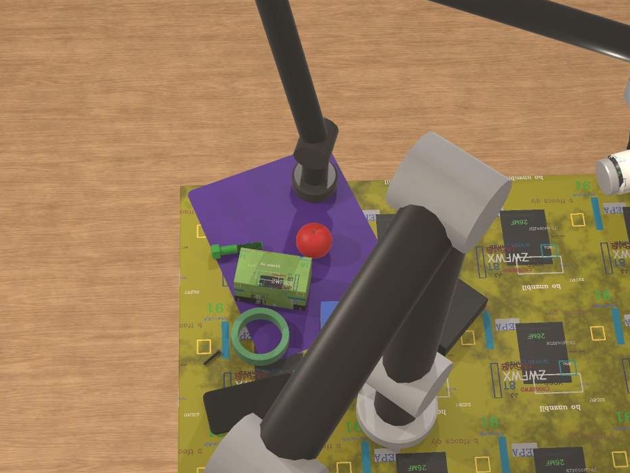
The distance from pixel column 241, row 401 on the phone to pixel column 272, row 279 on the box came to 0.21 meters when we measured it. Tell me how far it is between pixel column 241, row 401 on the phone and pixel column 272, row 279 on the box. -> 0.21 meters.
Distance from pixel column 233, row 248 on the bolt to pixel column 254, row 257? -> 0.08 meters.
